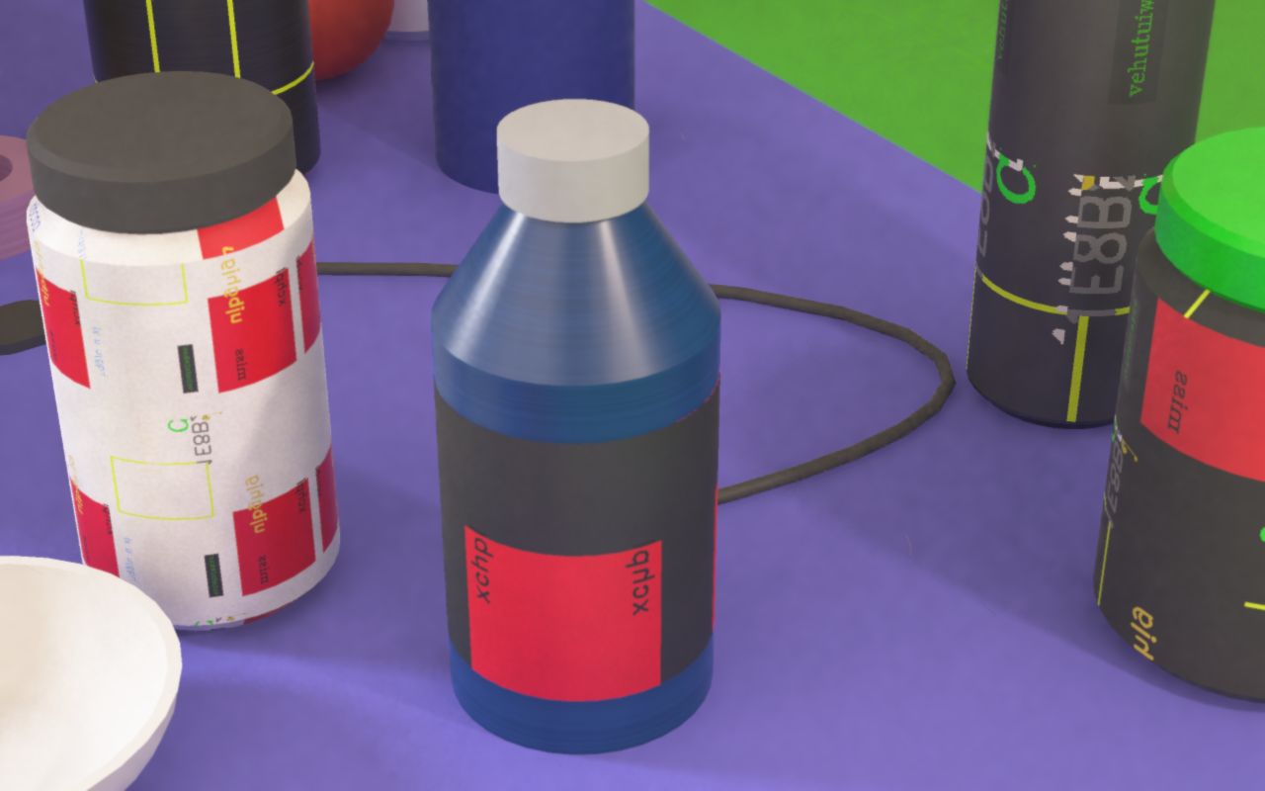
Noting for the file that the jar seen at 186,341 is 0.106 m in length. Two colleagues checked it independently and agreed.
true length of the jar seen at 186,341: 0.106 m
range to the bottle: 0.35 m
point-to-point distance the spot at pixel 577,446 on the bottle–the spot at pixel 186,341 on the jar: 0.077 m
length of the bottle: 0.117 m
